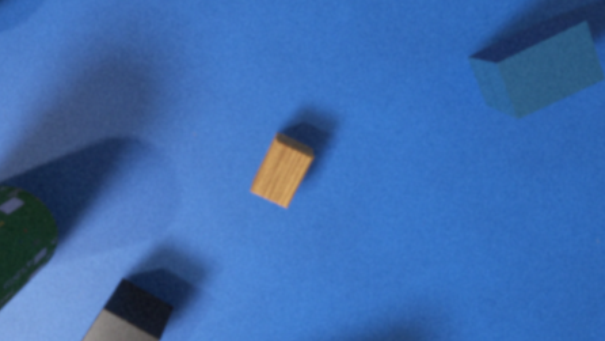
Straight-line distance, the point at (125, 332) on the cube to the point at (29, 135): 143 millimeters.
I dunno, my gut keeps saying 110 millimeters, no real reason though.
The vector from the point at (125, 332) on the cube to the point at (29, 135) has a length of 143 millimeters.
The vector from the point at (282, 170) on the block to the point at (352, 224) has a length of 70 millimeters.
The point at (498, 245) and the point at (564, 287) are 60 millimeters apart.
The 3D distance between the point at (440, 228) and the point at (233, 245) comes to 143 millimeters.
